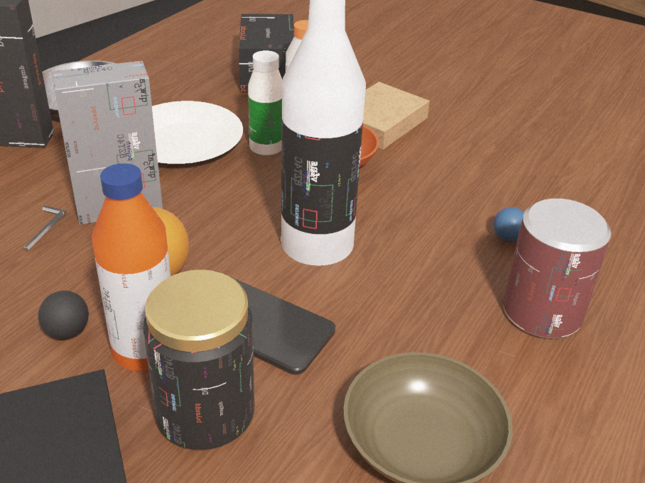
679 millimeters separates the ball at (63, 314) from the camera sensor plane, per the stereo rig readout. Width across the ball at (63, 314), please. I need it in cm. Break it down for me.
Depth = 67.9 cm, as given
Edge pixels: (38, 314), (88, 314)
Apparent size = 88 - 38 = 50 px
Focal length ≈ 780 px
Actual size = depth * apparent size / focal length = 67.9 * 50 / 780 = 4.4 cm
